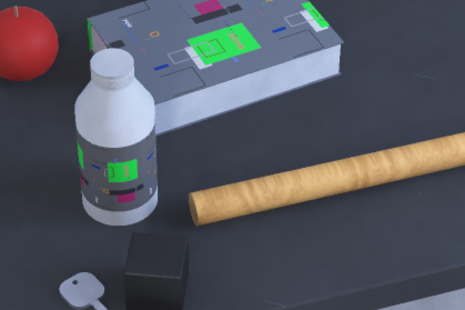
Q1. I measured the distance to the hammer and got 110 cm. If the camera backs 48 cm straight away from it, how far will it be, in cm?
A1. 158 cm

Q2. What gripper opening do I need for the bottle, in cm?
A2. 5.2 cm

